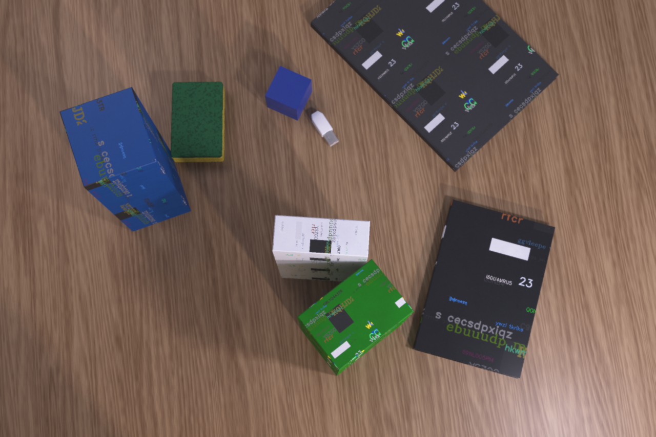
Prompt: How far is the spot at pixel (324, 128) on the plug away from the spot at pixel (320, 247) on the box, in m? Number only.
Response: 0.242

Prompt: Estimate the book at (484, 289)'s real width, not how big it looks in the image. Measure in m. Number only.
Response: 0.121

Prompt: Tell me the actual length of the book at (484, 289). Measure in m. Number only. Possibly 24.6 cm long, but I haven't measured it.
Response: 0.176

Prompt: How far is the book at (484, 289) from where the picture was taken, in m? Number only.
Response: 1.019

